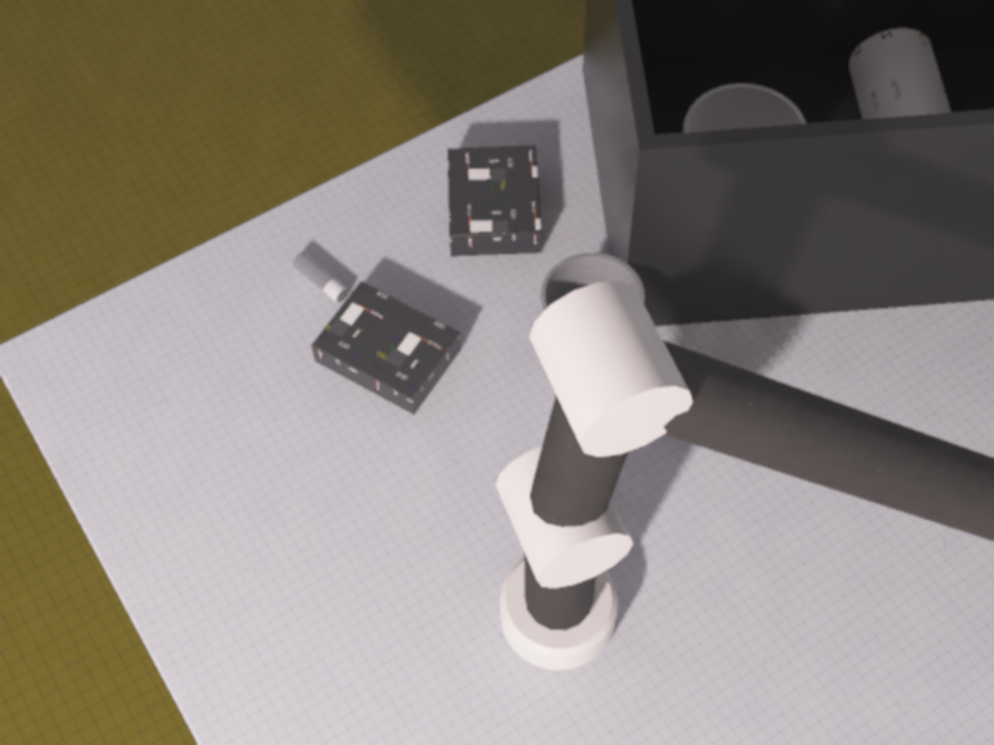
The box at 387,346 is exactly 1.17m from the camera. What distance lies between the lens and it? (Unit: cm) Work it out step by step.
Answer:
Depth = 117.0 cm (your figure)
Answer: 117.0 cm
